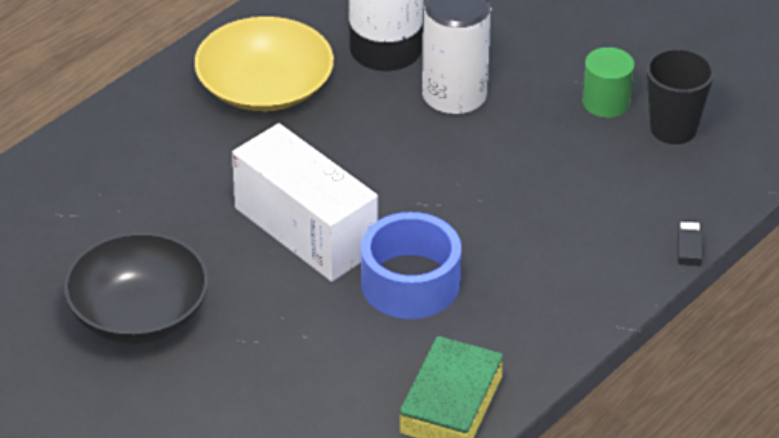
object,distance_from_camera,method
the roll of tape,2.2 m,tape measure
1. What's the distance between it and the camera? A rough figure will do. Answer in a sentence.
The range from the camera to the roll of tape is 2.2 m.
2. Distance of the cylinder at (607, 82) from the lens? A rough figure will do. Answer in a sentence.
The camera sees the cylinder at (607, 82) at a depth of 2.4 m.
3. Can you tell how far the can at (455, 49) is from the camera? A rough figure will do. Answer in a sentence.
The depth of the can at (455, 49) is 2.4 m.
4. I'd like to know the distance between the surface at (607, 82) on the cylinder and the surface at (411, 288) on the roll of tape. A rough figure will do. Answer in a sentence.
Measured point to point, the surface at (607, 82) on the cylinder and the surface at (411, 288) on the roll of tape are 0.4 m apart.
